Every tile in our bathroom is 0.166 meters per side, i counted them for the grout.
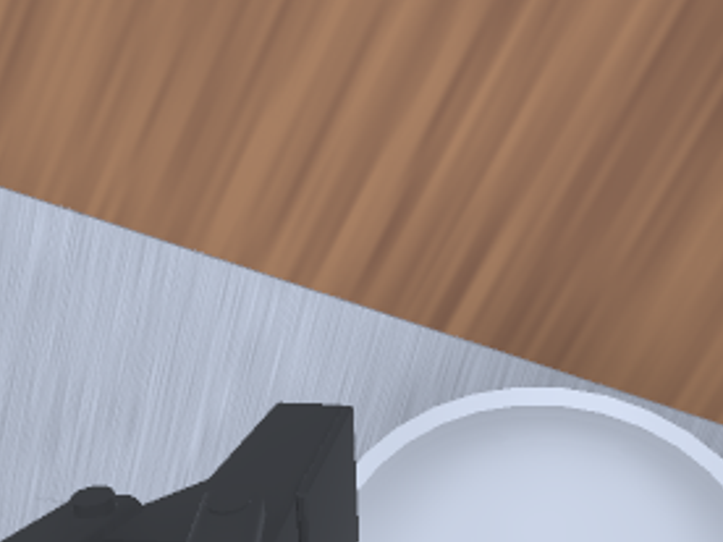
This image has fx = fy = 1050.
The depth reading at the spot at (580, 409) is 0.162 meters.
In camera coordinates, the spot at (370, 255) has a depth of 0.186 meters.
